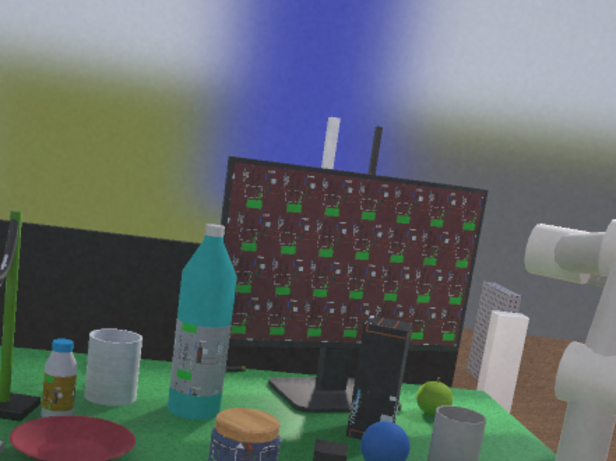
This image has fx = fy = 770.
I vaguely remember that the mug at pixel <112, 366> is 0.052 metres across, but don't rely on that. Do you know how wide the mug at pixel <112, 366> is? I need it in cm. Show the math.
Distance ≈ 125.9 cm
Opposite edges: (86, 364), (139, 370)
Size in pixels = √((139 - 86)² + (370 - 364)²) = 53 px
True size = distance × size in pixels / focal length = 125.9 × 53 / 770 = 8.7 cm
